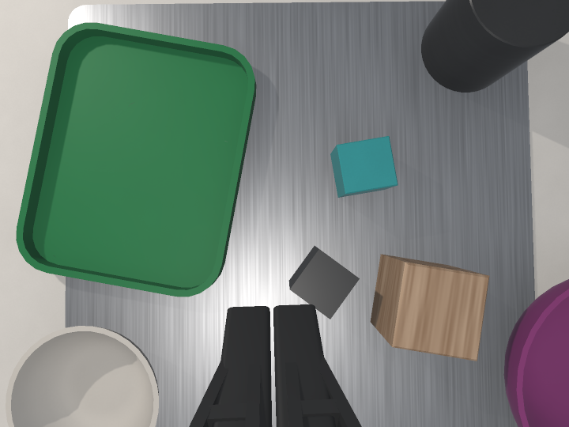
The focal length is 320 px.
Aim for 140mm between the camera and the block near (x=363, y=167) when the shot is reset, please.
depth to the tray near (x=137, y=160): 204mm
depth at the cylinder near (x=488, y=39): 157mm
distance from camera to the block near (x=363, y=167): 180mm
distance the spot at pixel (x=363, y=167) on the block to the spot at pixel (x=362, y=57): 81mm
